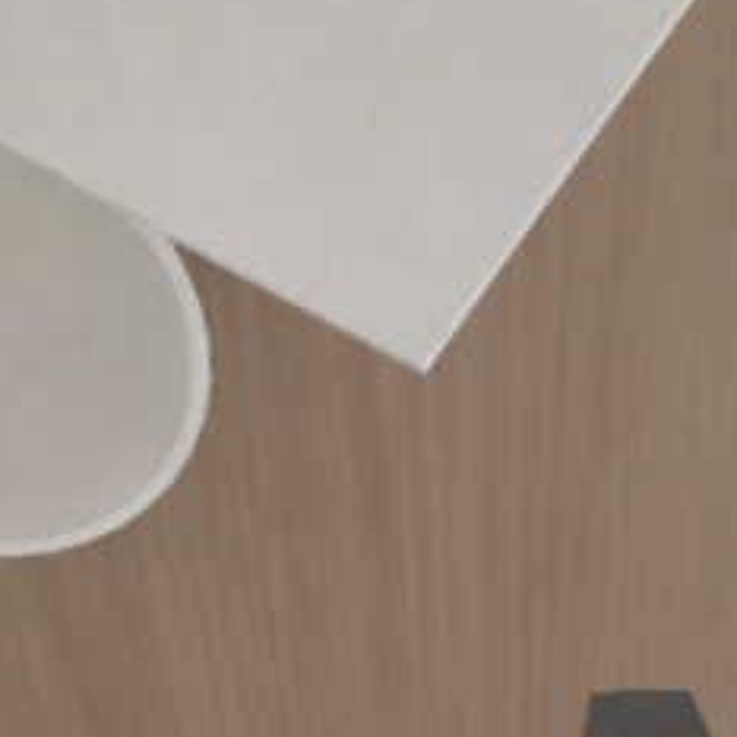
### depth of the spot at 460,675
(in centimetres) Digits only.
28.5

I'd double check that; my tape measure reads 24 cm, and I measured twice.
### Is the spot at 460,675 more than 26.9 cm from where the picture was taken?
no

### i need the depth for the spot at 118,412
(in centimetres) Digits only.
20

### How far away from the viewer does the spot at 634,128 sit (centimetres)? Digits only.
18.8

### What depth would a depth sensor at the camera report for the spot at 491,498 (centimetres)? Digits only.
21.9

